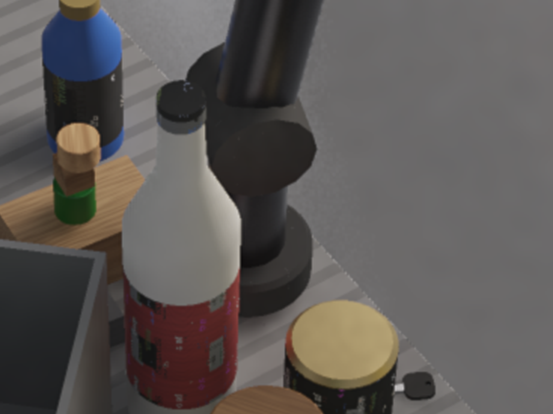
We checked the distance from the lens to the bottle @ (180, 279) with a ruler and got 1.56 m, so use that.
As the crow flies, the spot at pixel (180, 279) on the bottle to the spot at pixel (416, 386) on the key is 0.24 m.
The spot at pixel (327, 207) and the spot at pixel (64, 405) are 0.98 m apart.
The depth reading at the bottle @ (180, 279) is 1.56 m.
